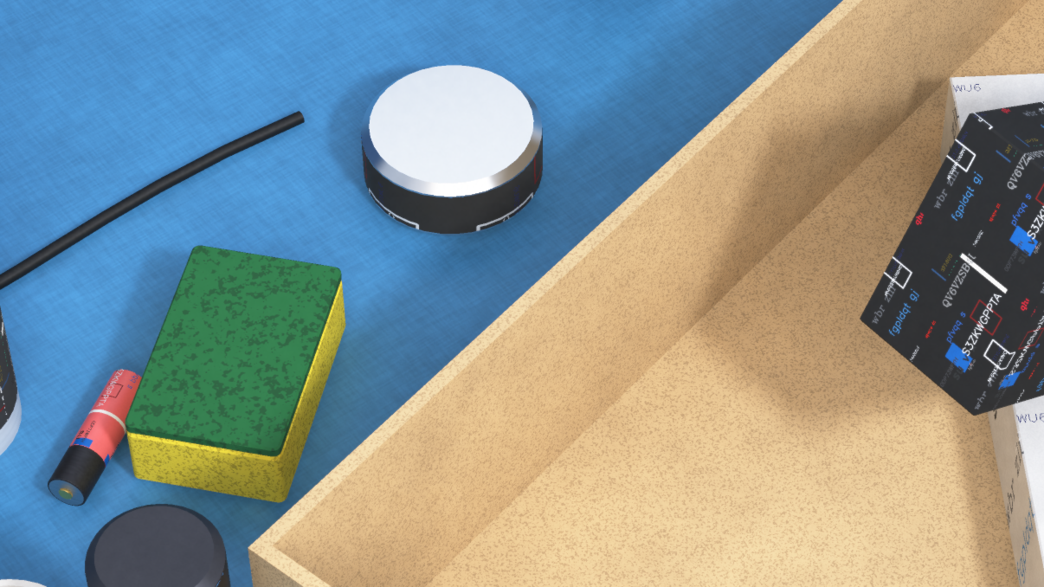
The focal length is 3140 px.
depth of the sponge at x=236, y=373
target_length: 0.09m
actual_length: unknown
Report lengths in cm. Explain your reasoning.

Physical size ≈ 11.2 cm
Edge pixels: (195, 488), (275, 257)
Size in pixels = √((275 - 195)² + (488 - 257)²) = 244 px
Depth = focal length · physical size / size in pixels = 3140 · 11.2 / 244 = 144.1 cm
